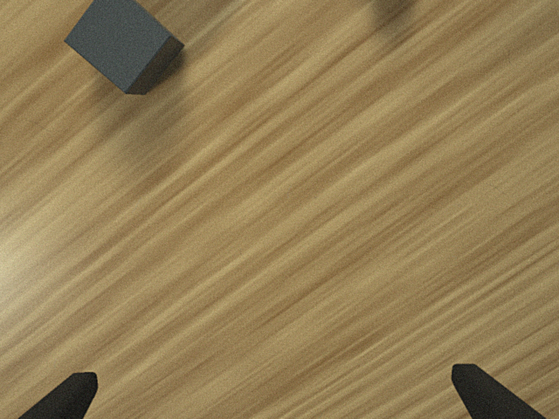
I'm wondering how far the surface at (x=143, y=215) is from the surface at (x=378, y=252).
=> About 12 centimeters.
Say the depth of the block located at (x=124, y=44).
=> About 15.5 centimeters.
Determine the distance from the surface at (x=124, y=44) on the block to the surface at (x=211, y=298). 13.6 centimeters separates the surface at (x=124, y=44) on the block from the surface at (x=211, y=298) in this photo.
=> 13.6 centimeters.
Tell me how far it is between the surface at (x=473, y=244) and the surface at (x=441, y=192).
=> About 3.7 centimeters.
